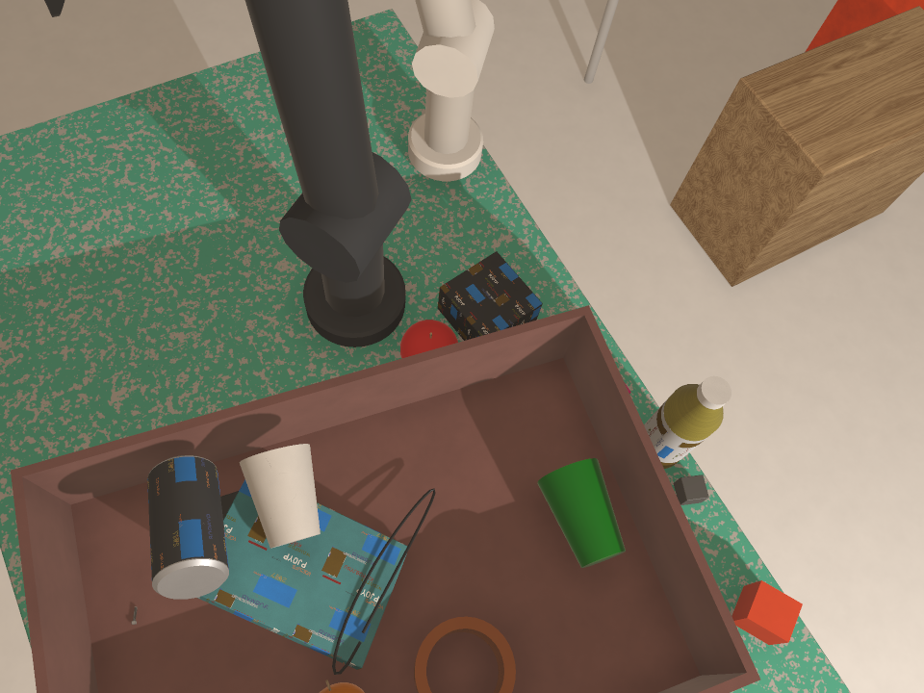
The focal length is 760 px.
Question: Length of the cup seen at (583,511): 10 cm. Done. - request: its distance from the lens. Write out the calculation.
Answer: True span ≈ 10.0 cm (given)
Endpoints: (565, 465), (603, 560)
Span in the image = √((603 - 565)² + (560 - 465)²) = 102 px
Distance = focal length × true span / span in the image = 760 × 10.0 / 102 = 74.5 cm
